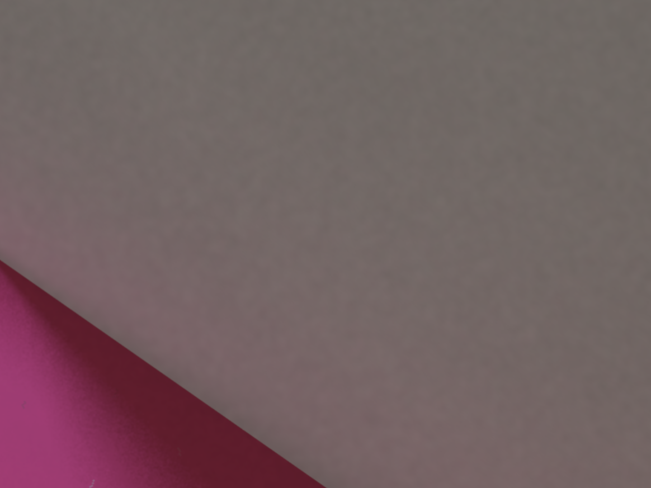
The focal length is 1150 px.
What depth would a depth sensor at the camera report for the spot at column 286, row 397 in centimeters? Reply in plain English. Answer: The depth of the spot at column 286, row 397 is 25.2 cm.
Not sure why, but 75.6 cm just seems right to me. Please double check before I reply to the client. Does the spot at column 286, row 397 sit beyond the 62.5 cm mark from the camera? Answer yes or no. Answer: no
